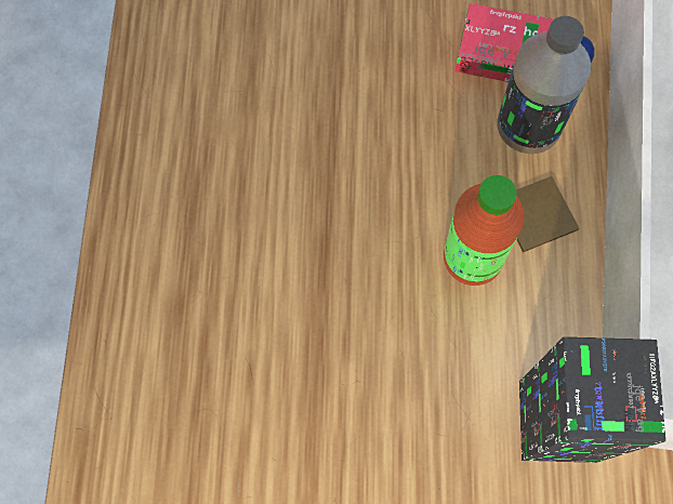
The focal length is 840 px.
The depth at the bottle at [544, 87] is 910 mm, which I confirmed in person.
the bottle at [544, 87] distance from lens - 910 mm
